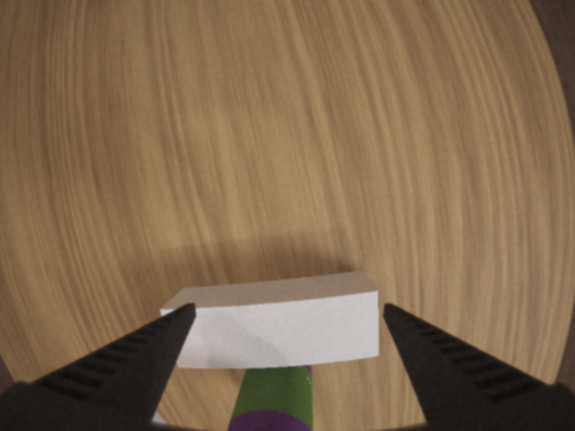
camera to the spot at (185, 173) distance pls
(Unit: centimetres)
20.4 cm
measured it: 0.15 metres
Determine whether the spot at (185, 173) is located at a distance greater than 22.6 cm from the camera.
No
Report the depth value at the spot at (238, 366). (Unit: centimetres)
12.7 cm
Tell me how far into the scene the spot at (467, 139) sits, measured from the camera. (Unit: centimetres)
13.9 cm
